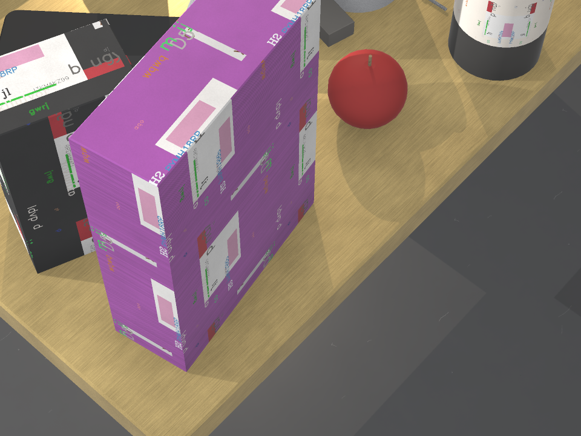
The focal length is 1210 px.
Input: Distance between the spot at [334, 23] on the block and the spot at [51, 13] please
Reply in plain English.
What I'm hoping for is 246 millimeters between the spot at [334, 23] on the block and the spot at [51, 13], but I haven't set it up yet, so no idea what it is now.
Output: The distance is about 234 millimeters.
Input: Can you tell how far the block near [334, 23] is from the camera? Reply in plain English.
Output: Approximately 988 millimeters.
